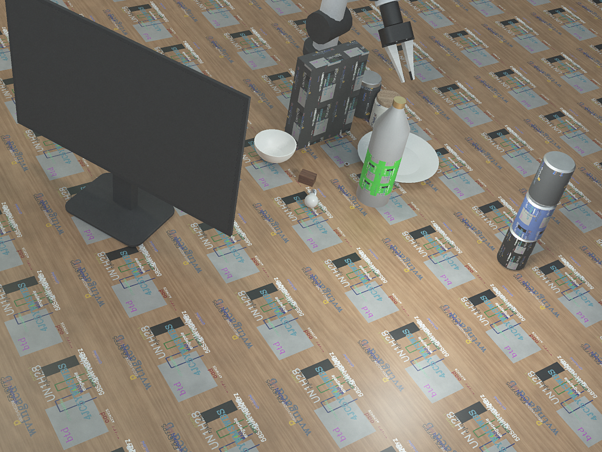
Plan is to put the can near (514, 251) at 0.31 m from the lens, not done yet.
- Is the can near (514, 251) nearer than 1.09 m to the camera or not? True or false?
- False.
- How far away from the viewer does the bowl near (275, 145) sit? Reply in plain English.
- The bowl near (275, 145) is at a depth of 2.31 m.
